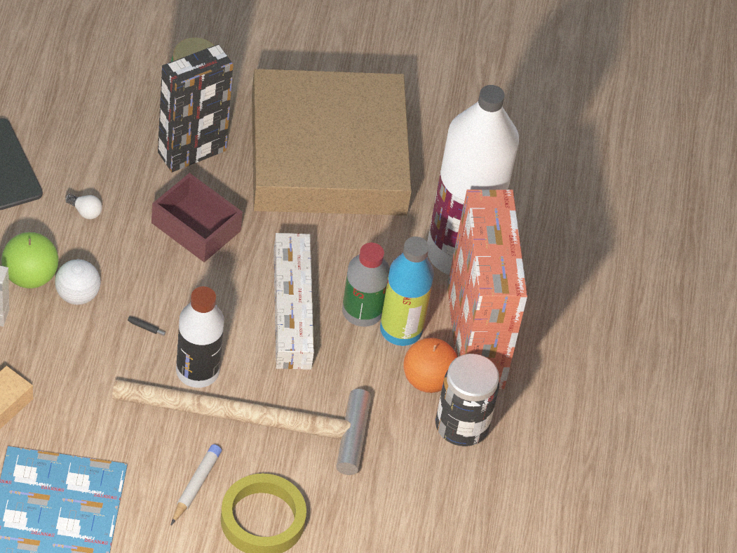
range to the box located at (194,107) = 3.33 m
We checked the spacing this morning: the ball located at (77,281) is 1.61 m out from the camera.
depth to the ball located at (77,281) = 1.61 m
